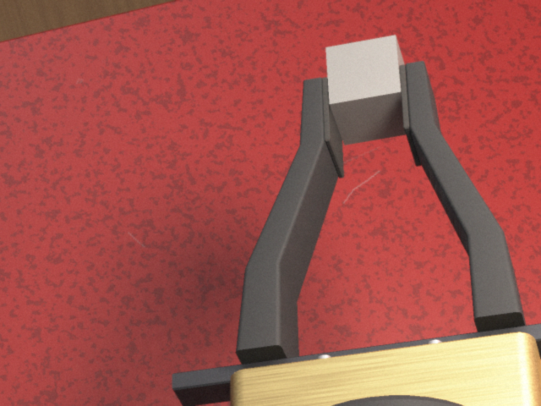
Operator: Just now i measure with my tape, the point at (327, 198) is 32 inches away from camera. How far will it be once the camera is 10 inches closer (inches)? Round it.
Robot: 22 inches.
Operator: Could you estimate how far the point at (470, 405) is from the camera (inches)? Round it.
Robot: About 28 inches.
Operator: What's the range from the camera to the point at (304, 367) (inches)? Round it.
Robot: About 29 inches.
